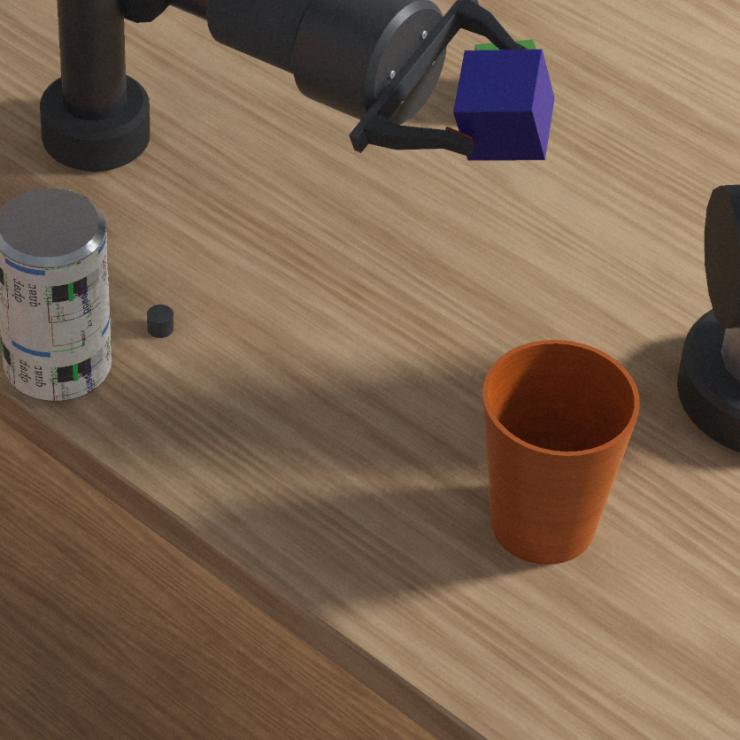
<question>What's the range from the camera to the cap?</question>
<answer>~1.57 m.</answer>
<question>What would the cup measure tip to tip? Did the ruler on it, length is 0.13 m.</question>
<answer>0.13 m.</answer>
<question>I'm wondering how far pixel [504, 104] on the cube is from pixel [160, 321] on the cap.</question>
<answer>~0.27 m.</answer>
